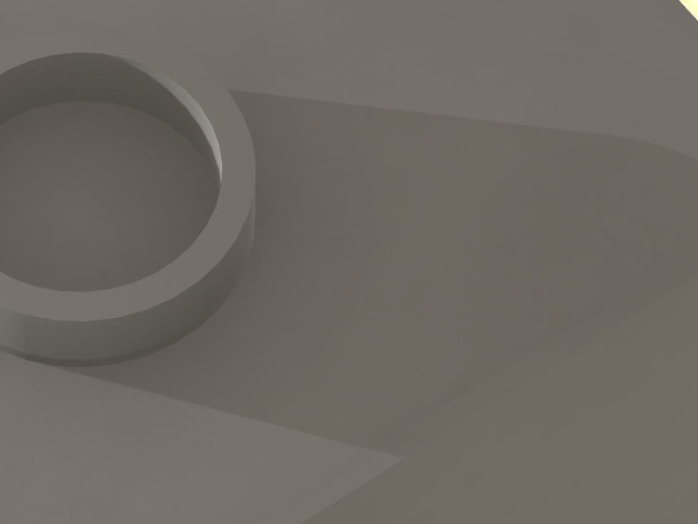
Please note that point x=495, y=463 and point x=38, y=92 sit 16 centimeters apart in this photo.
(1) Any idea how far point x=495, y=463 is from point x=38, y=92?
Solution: 16 centimeters.
